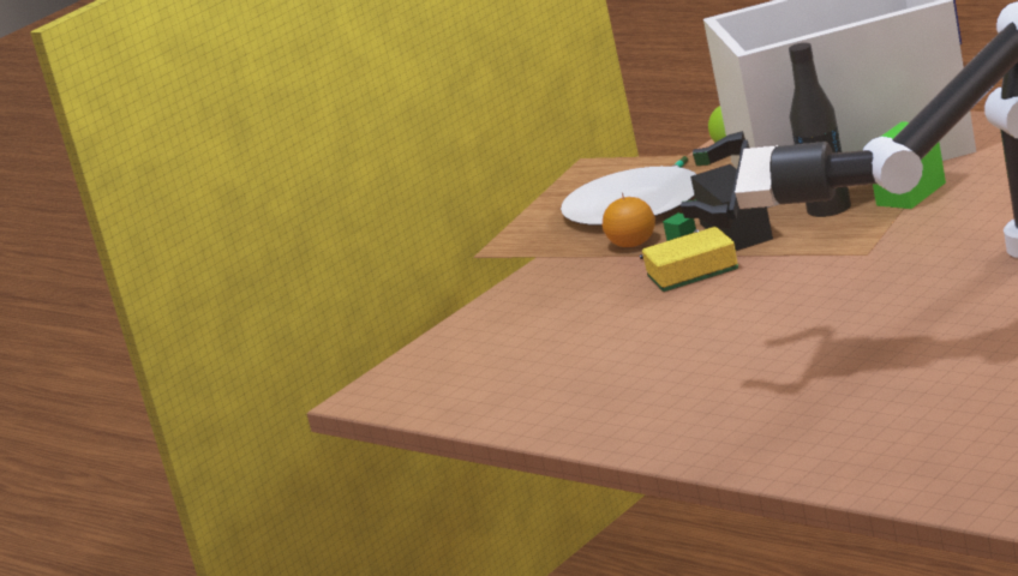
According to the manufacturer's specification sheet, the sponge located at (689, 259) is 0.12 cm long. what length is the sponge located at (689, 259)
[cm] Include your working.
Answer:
0.12 cm can't be right, so I'll go by the picture.
Depth ≈ 315.1 cm
Endpoints: (647, 272), (733, 245)
Span in the image = √((733 − 647)² + (272 − 245)²) = 90 px
Focal length ≈ 2440 px
Actual span = depth × span in the image / focal length = 315.1 × 90 / 2440 = 11.6 cm
